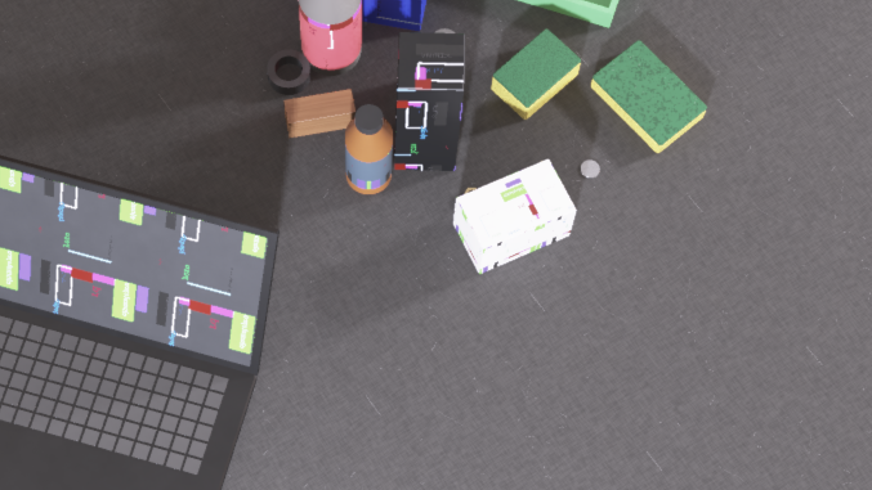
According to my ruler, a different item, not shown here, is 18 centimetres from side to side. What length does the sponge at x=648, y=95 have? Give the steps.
Depth ≈ 209.8 cm
Edge pixels: (613, 60), (683, 131)
Span in pixels = sqrt((683 - 613)^2 + (131 - 60)^2) = 100 px
Focal length ≈ 1840 px
Actual span = depth * span in pixels / focal length = 209.8 * 100 / 1840 = 11.4 cm
